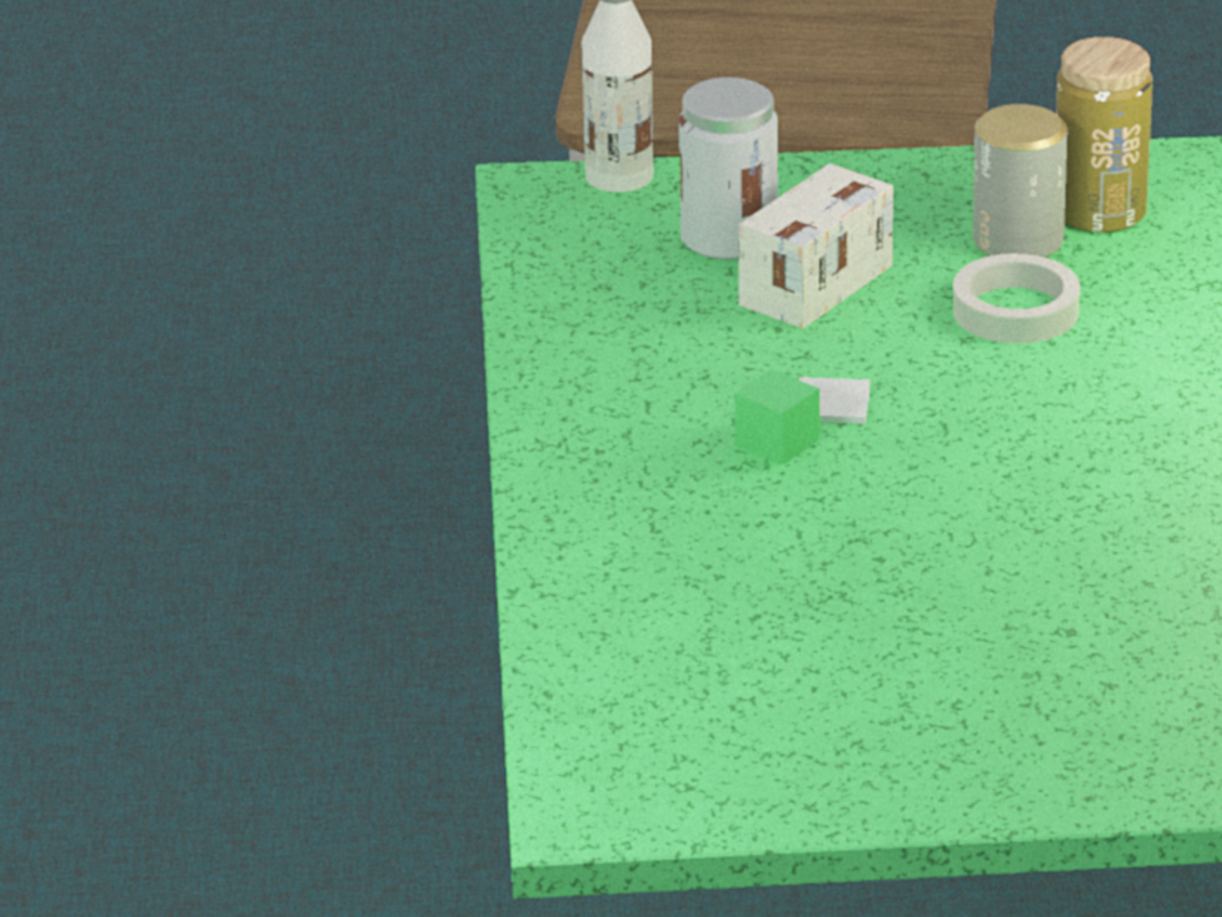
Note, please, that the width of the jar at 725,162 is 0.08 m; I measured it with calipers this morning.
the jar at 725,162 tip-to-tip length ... 0.15 m
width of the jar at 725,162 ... 0.08 m
